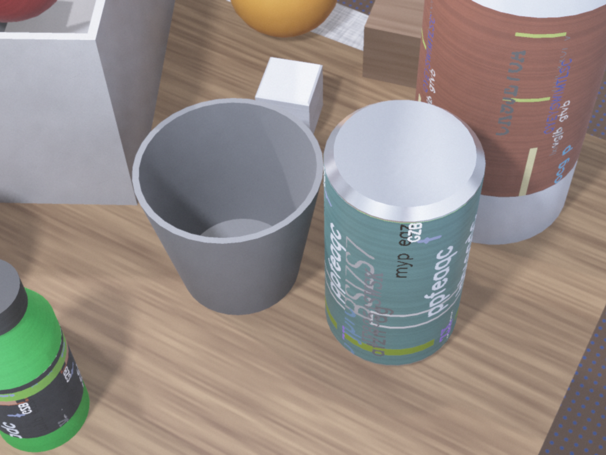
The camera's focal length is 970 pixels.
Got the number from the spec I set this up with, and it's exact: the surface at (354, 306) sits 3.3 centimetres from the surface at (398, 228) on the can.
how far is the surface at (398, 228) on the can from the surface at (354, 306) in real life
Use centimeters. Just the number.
3.3
